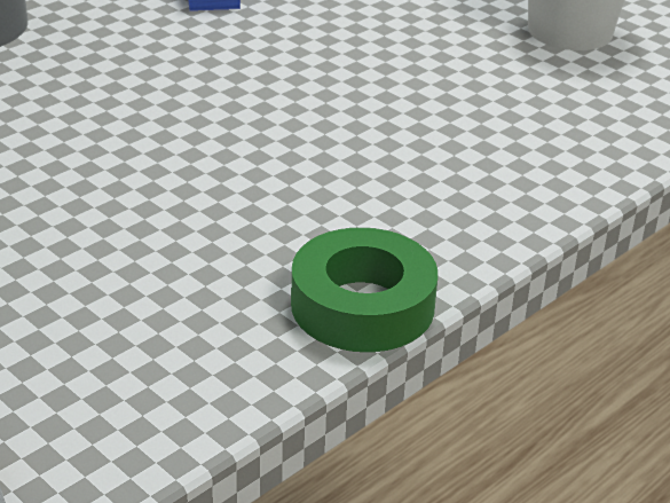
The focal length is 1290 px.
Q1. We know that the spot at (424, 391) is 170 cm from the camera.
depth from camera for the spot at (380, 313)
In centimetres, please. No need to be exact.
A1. 49 cm

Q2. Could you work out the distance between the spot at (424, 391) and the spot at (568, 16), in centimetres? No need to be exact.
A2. 105 cm

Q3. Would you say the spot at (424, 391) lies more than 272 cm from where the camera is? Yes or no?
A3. No

